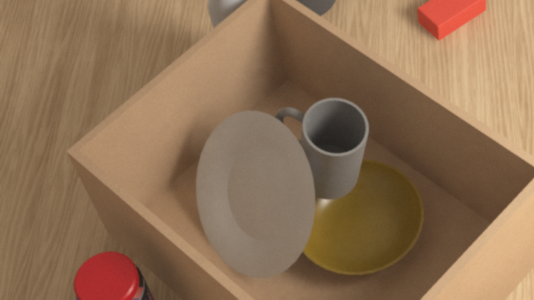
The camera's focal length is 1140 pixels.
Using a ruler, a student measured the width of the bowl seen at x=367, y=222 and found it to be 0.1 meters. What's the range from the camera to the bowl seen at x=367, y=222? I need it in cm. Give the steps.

Physical size ≈ 10.0 cm, as given
Edge pixels: (315, 262), (413, 183)
Apparent size = √((413 - 315)² + (262 - 183)²) = 126 px
Distance from the camera = focal length · physical size / apparent size = 1140 · 10.0 / 126 = 90.5 cm
